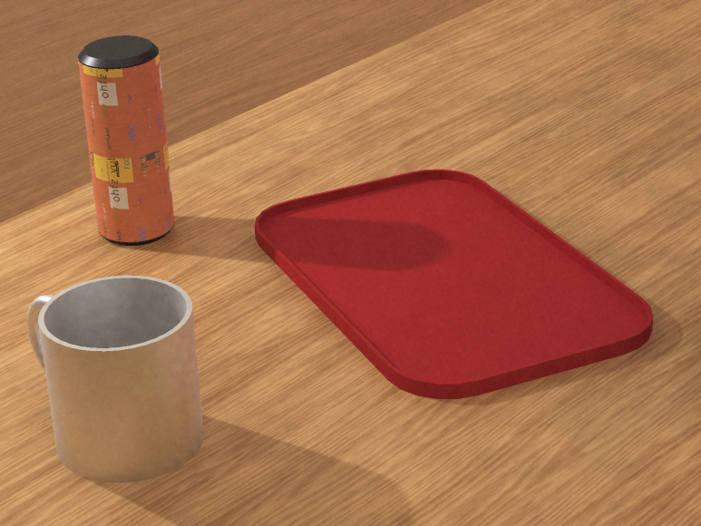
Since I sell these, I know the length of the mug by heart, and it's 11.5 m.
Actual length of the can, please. 14cm
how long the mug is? Roughly 11.5cm. The 11.5 m figure must have the wrong number or unit.
